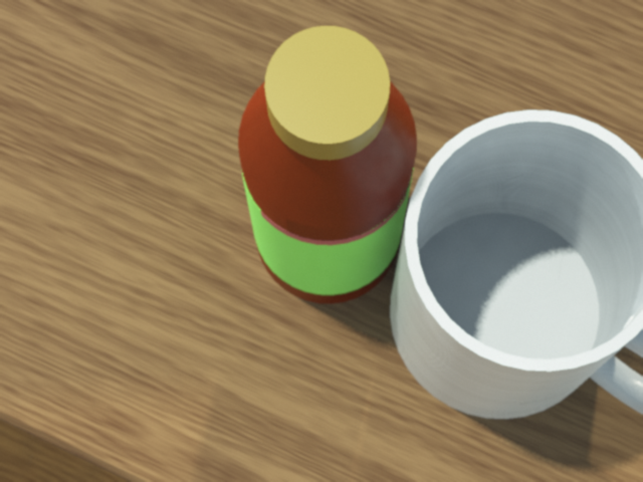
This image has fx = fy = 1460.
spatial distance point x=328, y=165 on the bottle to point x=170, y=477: 15 cm
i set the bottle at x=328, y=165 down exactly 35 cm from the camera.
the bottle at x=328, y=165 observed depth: 35 cm
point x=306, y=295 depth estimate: 46 cm
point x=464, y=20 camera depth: 49 cm
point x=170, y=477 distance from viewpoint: 45 cm
